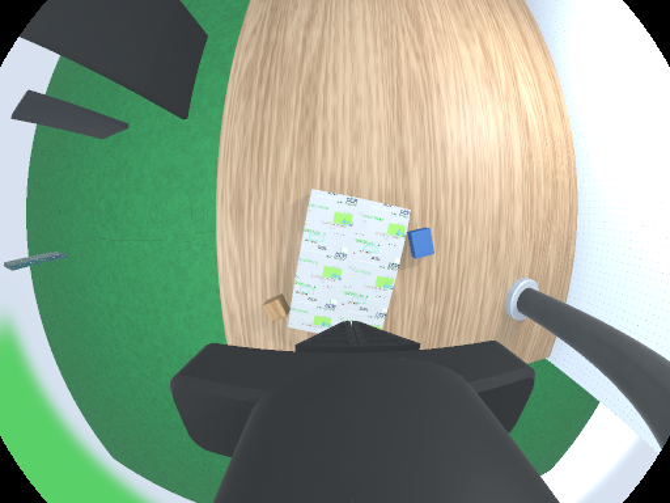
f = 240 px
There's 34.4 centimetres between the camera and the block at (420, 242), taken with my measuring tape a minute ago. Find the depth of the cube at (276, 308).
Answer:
35.3 centimetres.
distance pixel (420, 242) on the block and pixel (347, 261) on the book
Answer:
11.5 centimetres.
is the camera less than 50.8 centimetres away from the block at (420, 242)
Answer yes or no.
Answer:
Yes.
